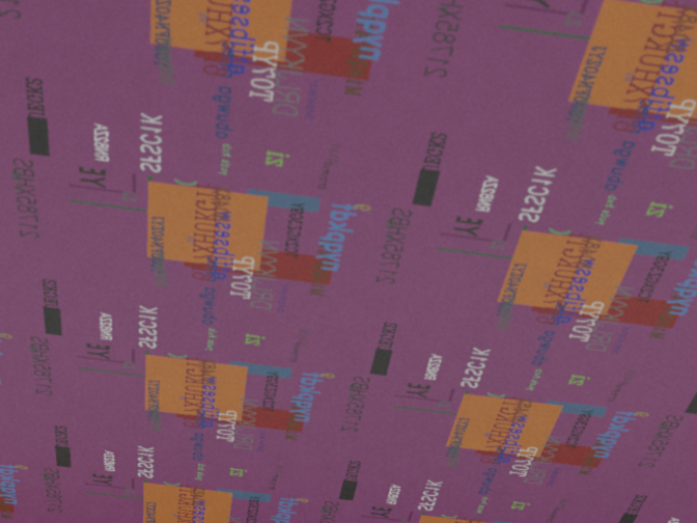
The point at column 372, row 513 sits 0.47 m from the camera.
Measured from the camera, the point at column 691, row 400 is 0.4 m away.
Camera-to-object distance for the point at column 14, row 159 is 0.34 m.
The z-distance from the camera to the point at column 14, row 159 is 0.34 m.
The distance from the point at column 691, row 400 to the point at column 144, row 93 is 0.15 m.
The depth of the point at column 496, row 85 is 0.31 m.
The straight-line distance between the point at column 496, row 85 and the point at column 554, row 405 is 0.12 m.
